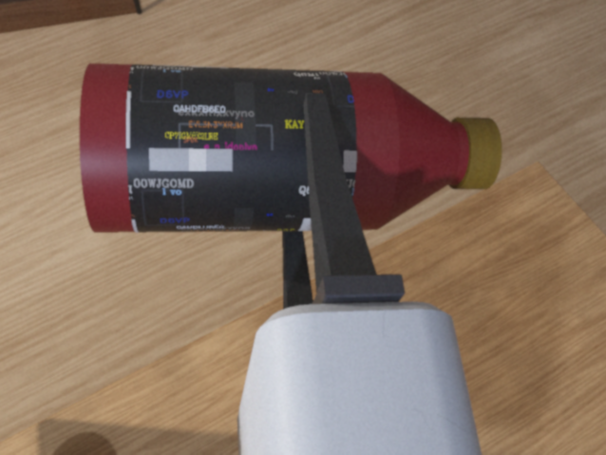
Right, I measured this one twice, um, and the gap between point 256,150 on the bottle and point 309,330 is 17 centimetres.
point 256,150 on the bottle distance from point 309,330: 17 centimetres.
